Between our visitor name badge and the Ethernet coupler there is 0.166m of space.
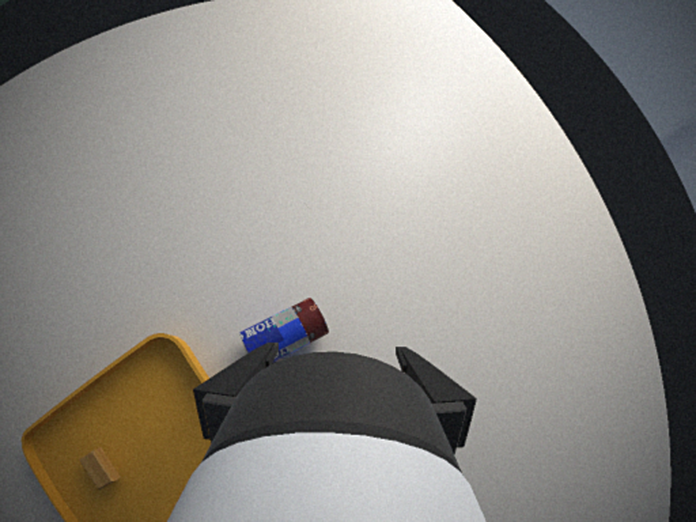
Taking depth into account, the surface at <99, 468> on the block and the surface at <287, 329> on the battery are 0.168m apart.
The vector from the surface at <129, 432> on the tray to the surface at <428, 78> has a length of 0.433m.
